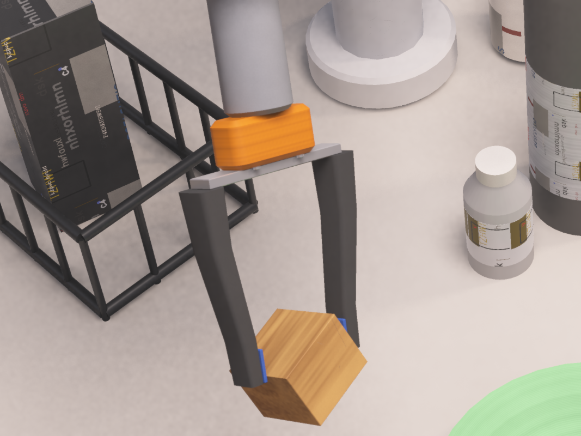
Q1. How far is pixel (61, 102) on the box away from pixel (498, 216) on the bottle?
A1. roughly 0.342 meters

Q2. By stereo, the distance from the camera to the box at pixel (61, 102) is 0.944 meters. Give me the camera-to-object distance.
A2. 0.944 meters

